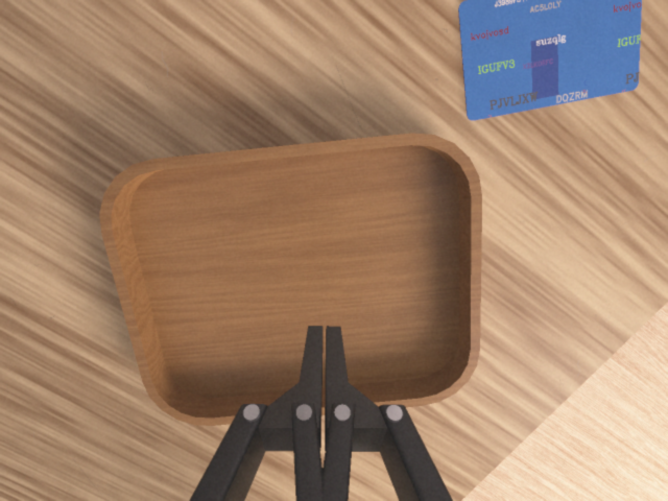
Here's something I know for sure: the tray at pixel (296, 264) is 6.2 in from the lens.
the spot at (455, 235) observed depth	6.1 in
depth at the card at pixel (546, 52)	5.5 in
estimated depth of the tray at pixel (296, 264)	6.2 in
